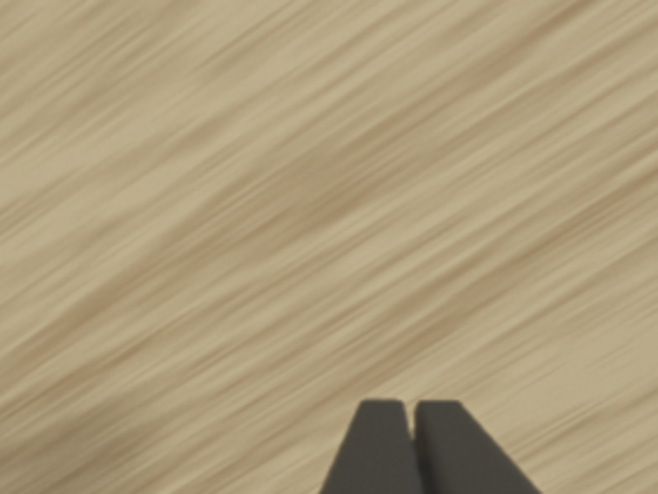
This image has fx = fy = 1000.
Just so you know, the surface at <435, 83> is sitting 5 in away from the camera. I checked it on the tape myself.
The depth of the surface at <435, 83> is 5 in.
